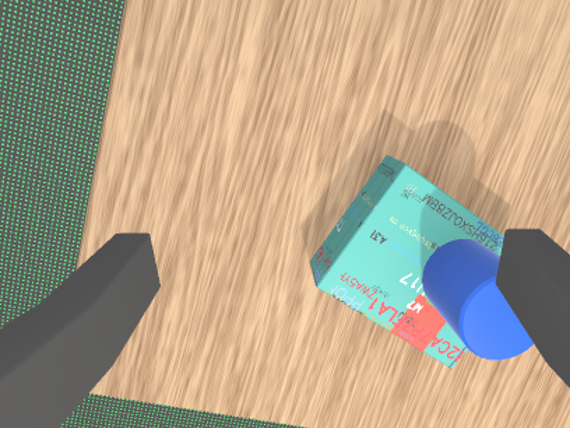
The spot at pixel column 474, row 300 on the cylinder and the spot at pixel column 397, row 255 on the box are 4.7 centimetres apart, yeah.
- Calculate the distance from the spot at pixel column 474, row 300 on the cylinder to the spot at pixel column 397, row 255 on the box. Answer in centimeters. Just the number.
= 4.7
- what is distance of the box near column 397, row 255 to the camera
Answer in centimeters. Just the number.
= 19.8
